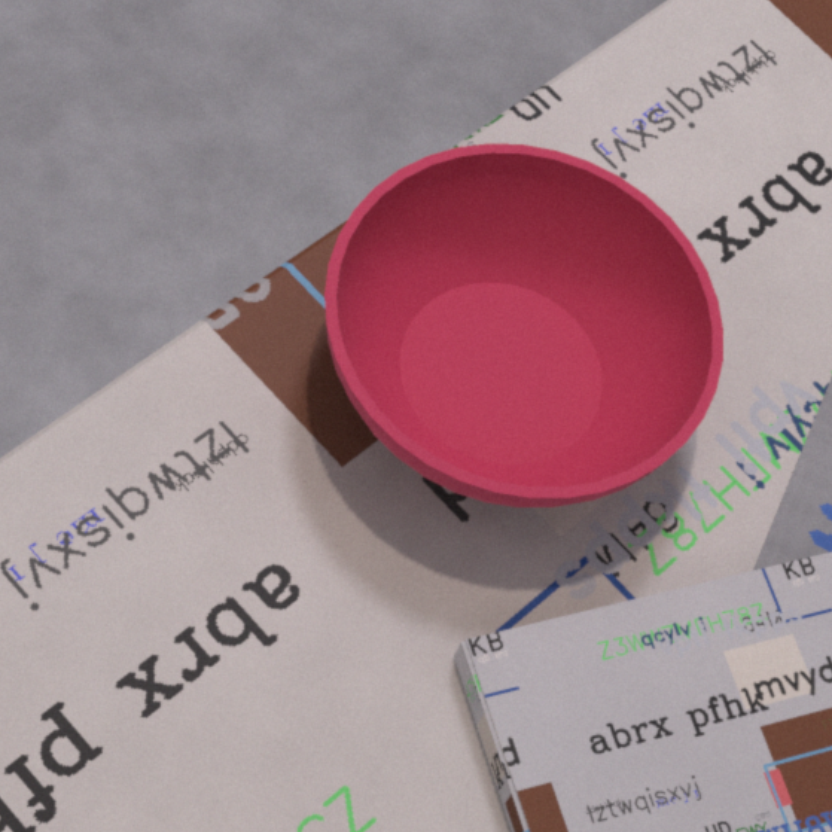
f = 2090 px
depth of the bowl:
567 mm
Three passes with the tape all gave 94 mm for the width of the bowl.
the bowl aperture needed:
94 mm
